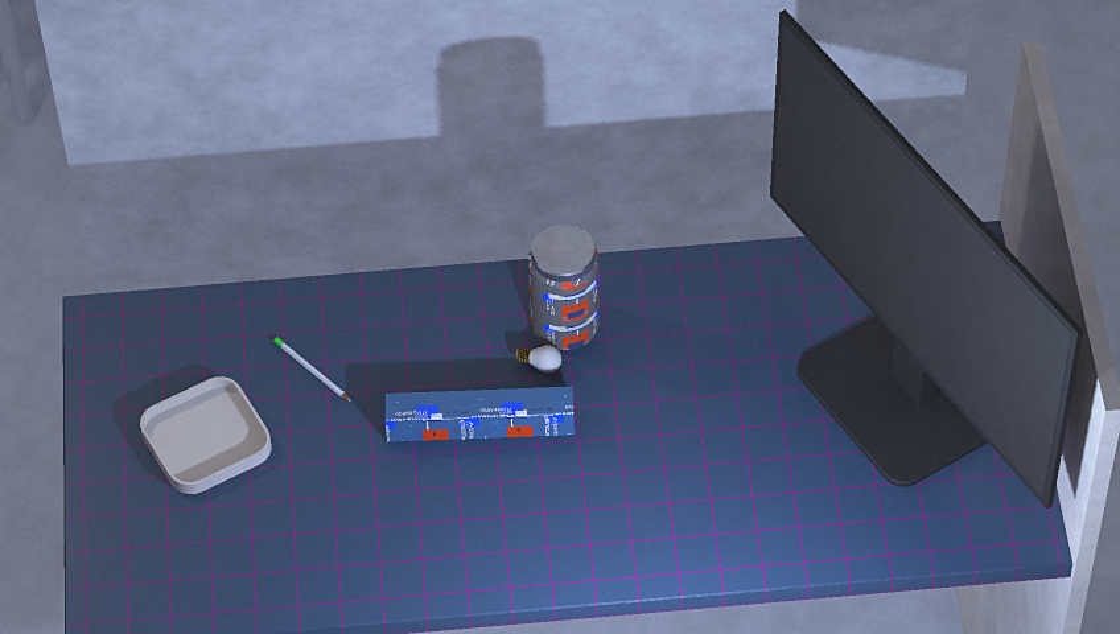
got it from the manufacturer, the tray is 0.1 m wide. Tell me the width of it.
0.1 m
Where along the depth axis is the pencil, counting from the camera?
about 3.19 m
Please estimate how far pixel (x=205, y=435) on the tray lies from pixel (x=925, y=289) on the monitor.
about 0.67 m
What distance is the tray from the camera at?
about 3.15 m
